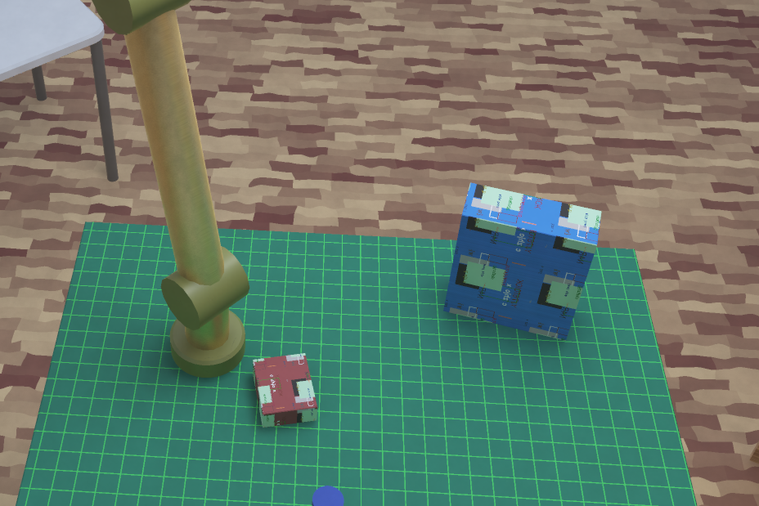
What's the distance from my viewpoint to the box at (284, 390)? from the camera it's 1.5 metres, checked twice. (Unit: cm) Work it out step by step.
Distance = 150.0 cm, as given
No estimate is needed, so the answer is 150.0 cm.
